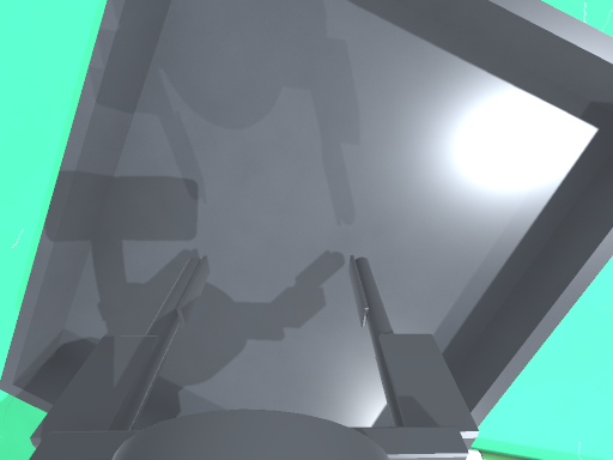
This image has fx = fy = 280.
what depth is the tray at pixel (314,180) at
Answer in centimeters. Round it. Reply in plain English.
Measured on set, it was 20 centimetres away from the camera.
The camera is 20 centimetres from the tray at pixel (314,180).
